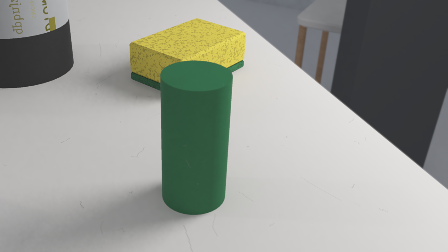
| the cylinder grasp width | 3.4 centimeters |
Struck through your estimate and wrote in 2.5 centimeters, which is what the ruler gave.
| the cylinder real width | 2.5 centimeters |
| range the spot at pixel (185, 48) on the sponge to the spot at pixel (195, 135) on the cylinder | 11.6 centimeters |
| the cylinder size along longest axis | 6 centimeters |
